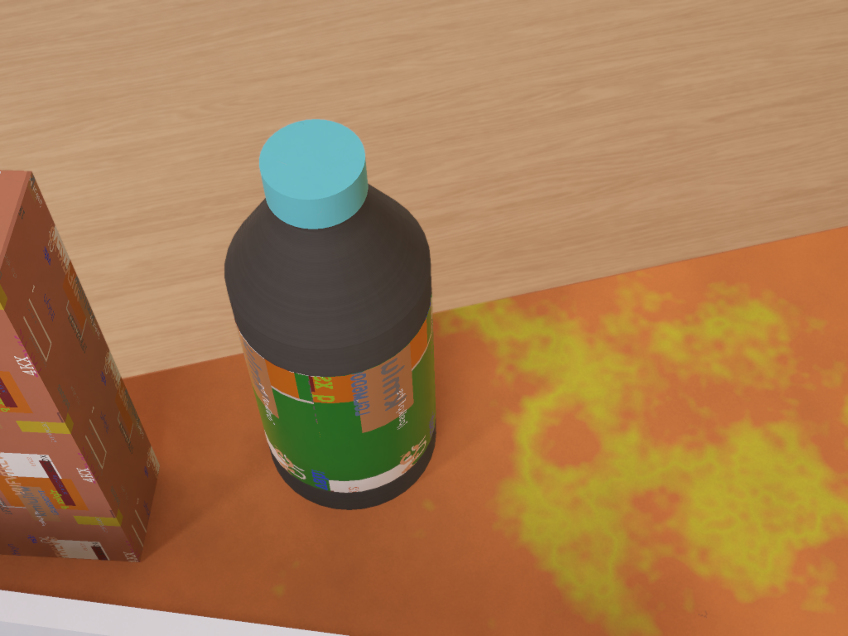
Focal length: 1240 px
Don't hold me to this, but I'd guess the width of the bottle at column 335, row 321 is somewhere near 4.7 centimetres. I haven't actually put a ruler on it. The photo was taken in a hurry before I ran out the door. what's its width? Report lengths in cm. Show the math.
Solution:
Distance ≈ 38.8 cm
Endpoints: (234, 318), (431, 310)
Size in pixels = √((431 − 234)² + (318 − 310)²) = 197 px
Physical size = distance × size in pixels / focal length = 38.8 × 197 / 1240 = 6.2 cm
